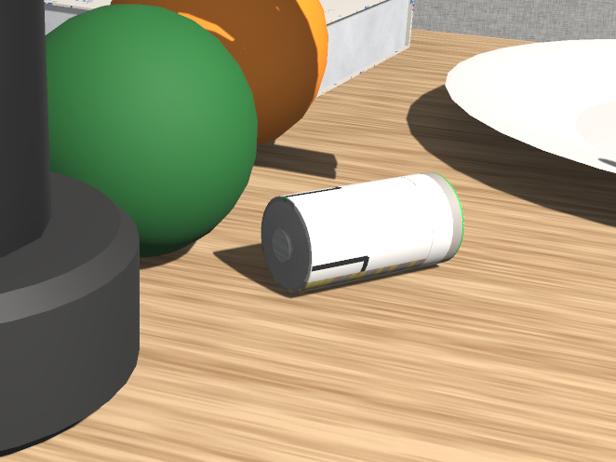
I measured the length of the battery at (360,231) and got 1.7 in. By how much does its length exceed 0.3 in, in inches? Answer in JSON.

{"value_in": 1.4}

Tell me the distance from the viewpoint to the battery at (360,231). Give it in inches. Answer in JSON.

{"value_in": 8.7}

